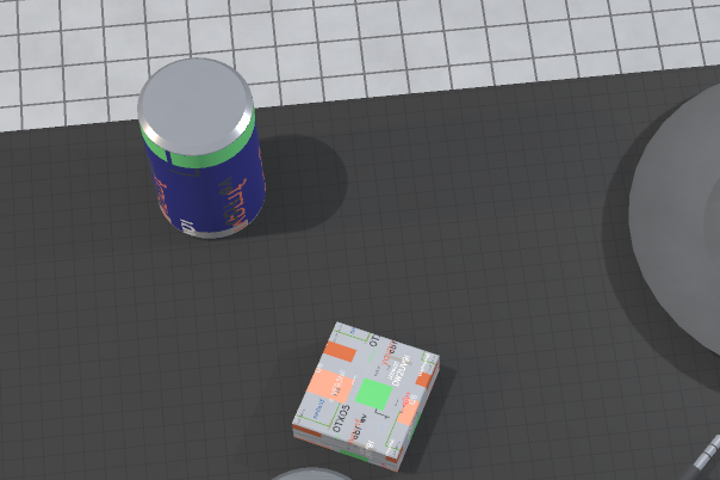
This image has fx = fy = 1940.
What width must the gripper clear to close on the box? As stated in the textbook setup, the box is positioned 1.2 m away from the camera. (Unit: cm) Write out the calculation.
Distance from the camera ≈ 120.0 cm (given)
Edge pixels: (312, 377), (419, 414)
Apparent size = √((419 - 312)² + (414 - 377)²) = 113 px
Actual size = distance from the camera × apparent size / focal length = 120.0 × 113 / 1940 = 7.0 cm
